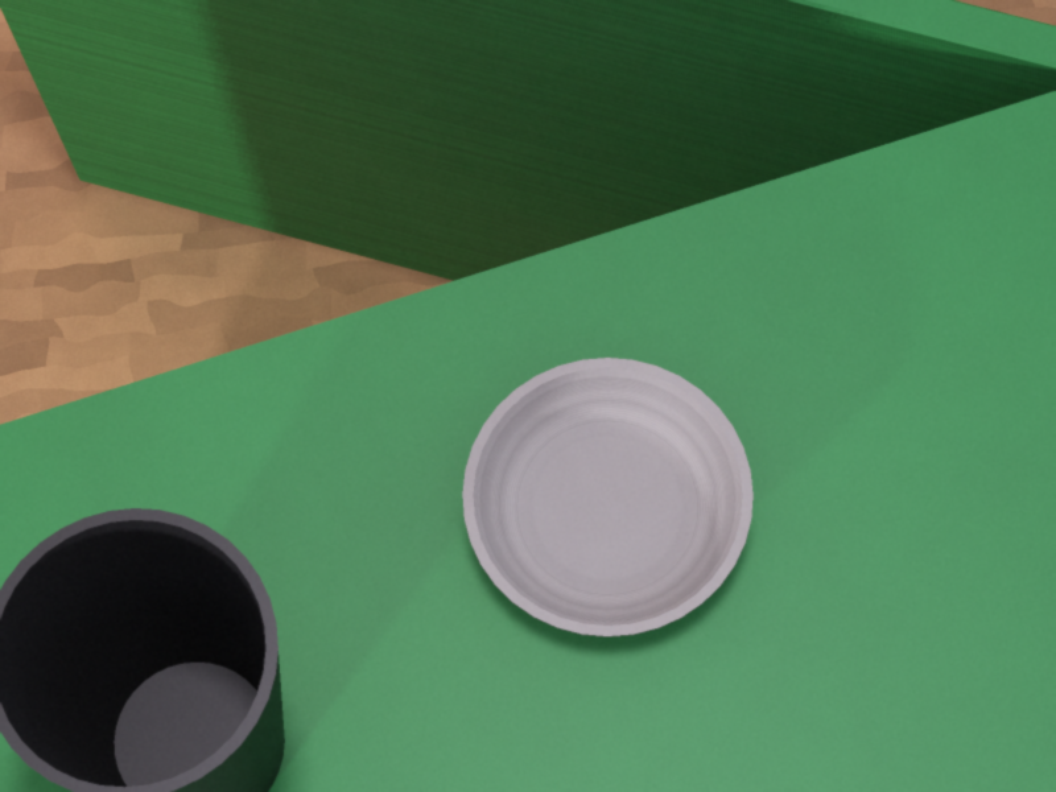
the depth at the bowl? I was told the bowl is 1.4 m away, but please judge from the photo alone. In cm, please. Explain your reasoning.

Actual size ≈ 8.1 cm
Endpoints: (508, 397), (708, 597)
Size in pixels = √((708 − 508)² + (597 − 397)²) = 283 px
Focal length ≈ 2660 px
Distance from the camera = focal length × actual size / size in pixels = 2660 × 8.1 / 283 = 76.1 cm
